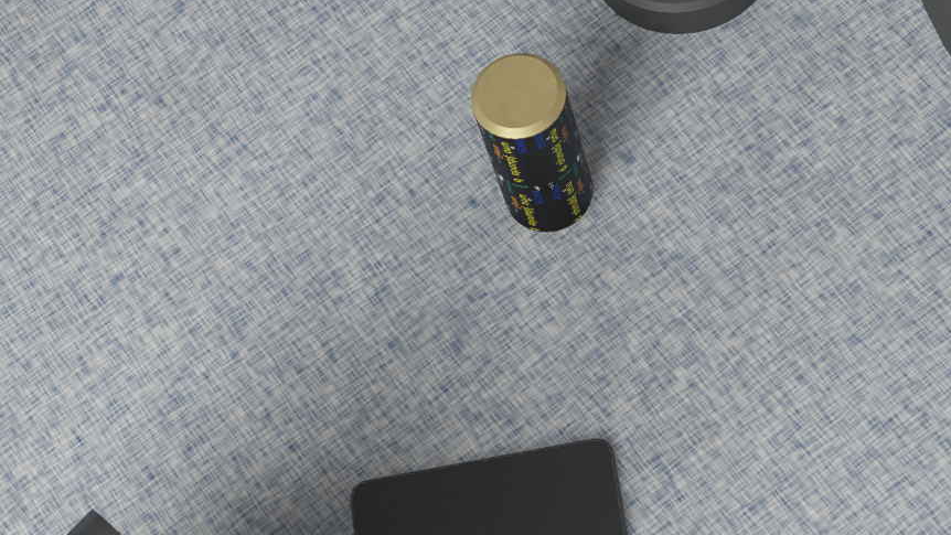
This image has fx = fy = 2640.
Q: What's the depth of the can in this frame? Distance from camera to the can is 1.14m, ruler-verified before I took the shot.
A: 1.14m
